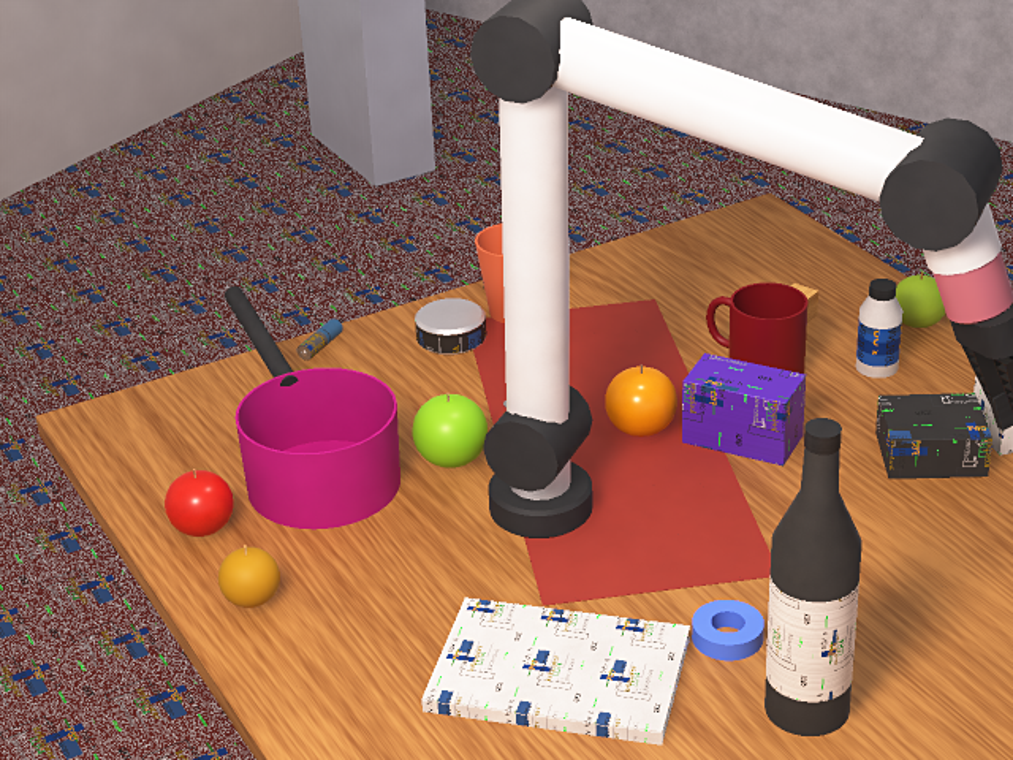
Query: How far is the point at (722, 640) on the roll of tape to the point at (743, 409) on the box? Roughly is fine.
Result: About 34 cm.
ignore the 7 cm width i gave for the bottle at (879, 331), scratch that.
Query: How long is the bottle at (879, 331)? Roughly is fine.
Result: About 12 cm.
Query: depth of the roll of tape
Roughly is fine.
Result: About 176 cm.
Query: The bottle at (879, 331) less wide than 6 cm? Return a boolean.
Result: True
